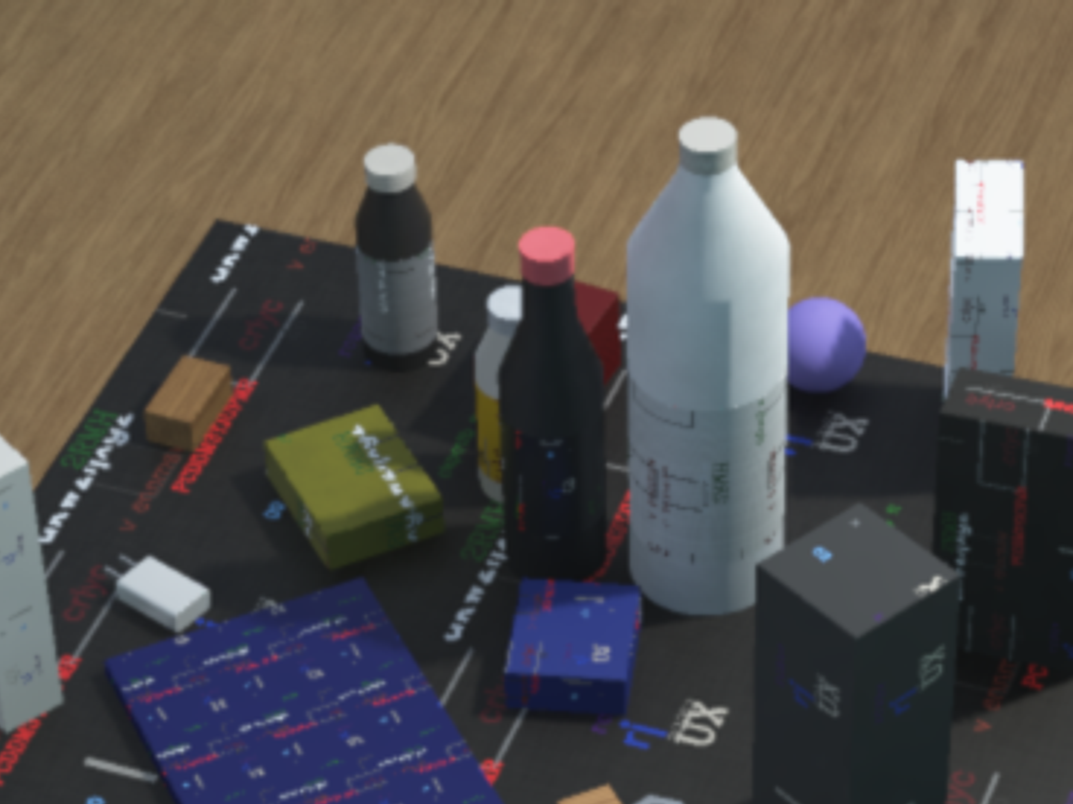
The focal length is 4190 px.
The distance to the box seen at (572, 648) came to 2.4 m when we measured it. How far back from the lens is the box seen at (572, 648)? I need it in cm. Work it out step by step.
Depth ≈ 240.0 cm (your figure)
Answer: 240.0 cm
